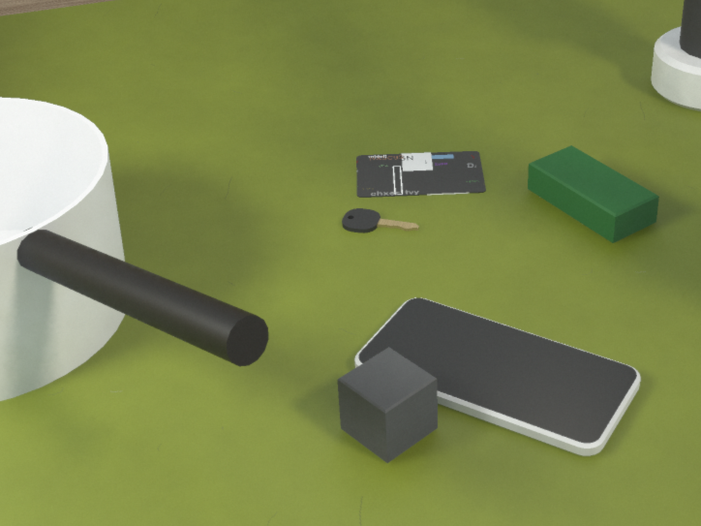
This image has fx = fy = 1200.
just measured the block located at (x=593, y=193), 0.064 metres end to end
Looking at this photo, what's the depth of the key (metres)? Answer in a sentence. The key has a depth from the camera of 0.571 metres.
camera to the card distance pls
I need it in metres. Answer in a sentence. Relative to the camera, the card sits at a depth of 0.61 metres.
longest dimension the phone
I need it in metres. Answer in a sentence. The longest visible dimension of the phone is 0.107 metres.
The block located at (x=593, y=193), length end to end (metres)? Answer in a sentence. The true length of the block located at (x=593, y=193), not its pixel size, is 0.064 metres.
